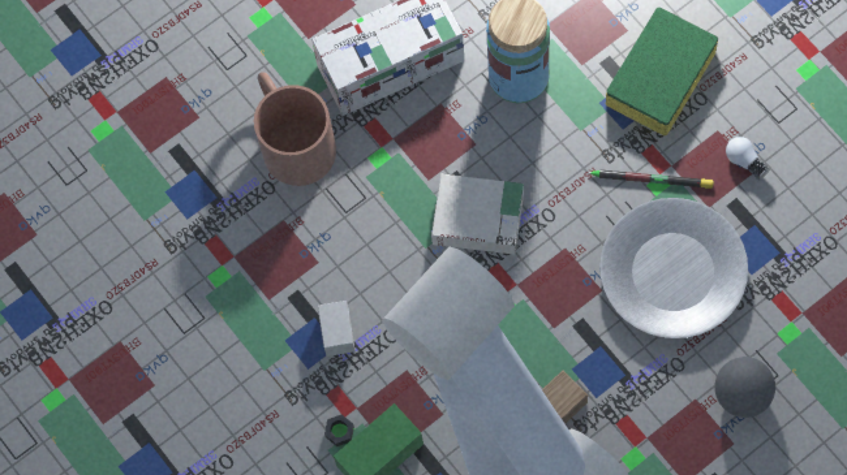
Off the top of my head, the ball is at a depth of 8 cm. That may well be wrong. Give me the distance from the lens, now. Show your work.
Real size ≈ 5.7 cm
Opposite edges: (714, 387), (774, 387)
Size in the image = 774 - 714 = 60 px
Focal length ≈ 2370 px
Depth = focal length × real size / size in the image = 2370 × 5.7 / 60 = 225.2 cm
